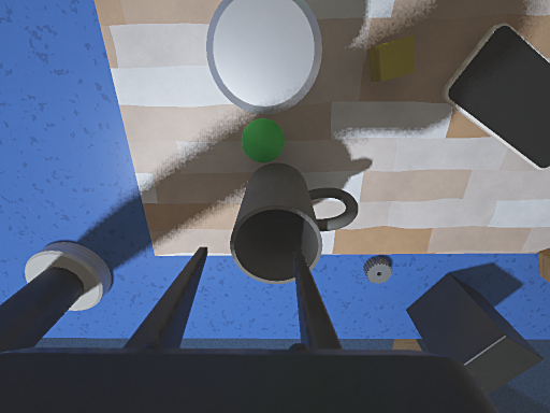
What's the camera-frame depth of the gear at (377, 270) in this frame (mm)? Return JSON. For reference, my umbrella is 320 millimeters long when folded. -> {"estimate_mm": 313}
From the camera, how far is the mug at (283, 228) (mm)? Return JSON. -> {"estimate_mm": 277}
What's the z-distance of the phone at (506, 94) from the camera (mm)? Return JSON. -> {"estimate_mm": 240}
